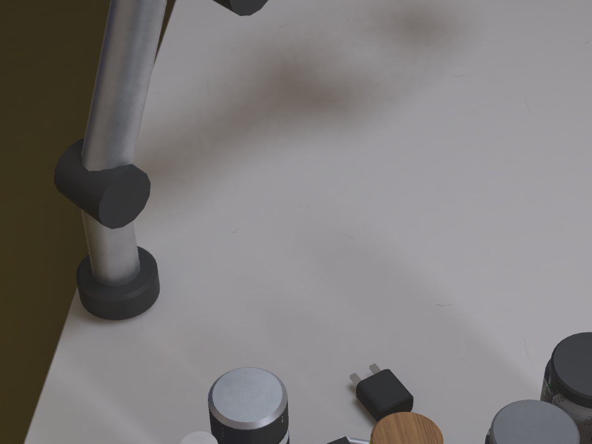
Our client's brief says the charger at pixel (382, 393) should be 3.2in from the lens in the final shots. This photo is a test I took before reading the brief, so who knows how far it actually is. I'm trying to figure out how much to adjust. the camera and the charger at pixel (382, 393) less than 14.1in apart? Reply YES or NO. NO
